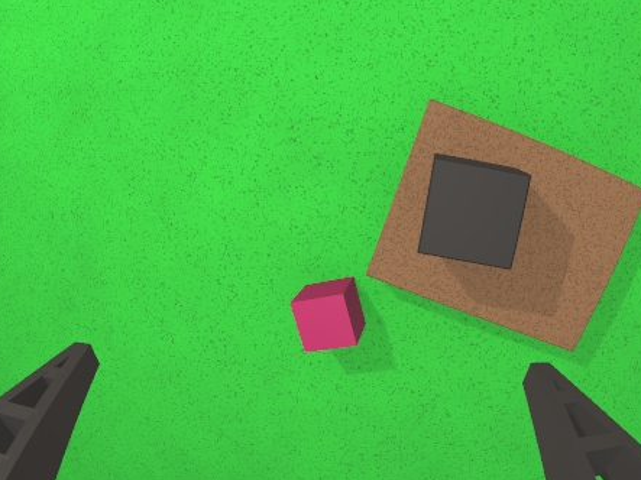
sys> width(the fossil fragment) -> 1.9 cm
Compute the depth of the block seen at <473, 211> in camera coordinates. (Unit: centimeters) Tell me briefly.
Looks like 15.1 cm.
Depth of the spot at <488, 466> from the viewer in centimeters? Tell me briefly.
About 23.4 cm.
